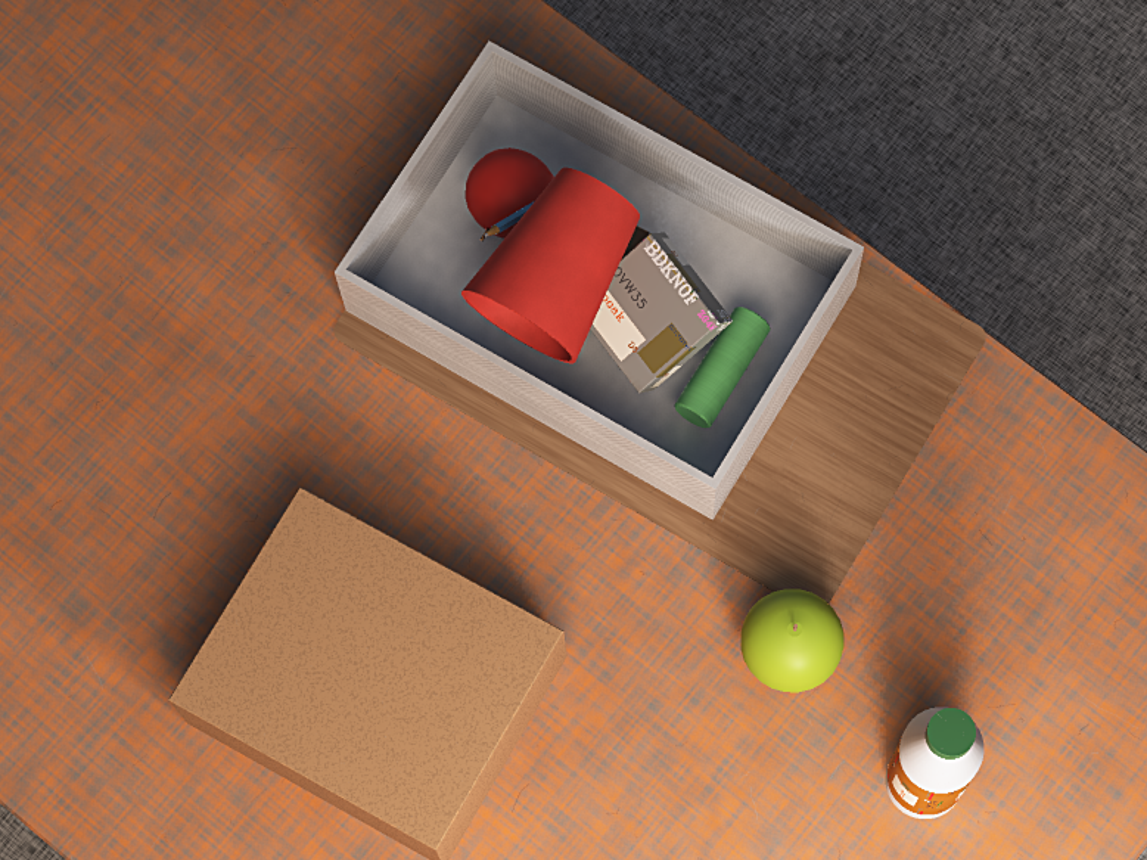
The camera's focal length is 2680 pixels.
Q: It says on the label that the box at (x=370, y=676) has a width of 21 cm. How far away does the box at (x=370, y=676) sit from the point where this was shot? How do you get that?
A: True span = 21.0 cm (given)
Edges: (231, 596), (510, 753)
Apparent span = sqrt((510 - 231)^2 + (753 - 596)^2) = 320 px
Depth = focal length * true span / apparent span = 2680 * 21.0 / 320 = 175.9 cm
